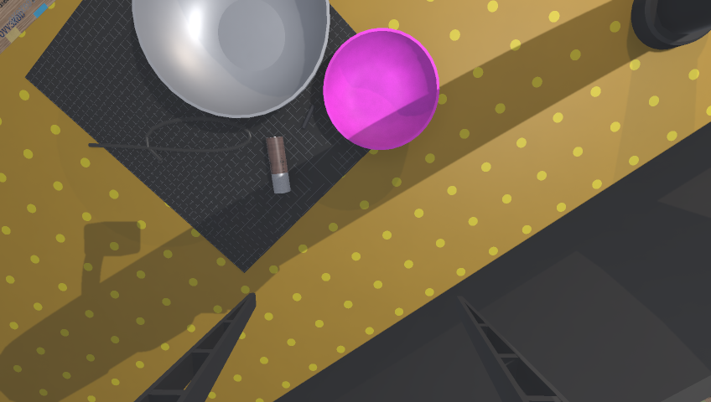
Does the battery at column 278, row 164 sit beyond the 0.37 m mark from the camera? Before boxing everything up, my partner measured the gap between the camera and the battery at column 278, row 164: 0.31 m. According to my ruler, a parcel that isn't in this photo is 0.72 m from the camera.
nope

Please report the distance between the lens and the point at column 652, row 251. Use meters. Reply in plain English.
0.32 m.

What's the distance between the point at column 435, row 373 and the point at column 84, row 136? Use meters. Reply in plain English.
Straight line: 0.47 m.

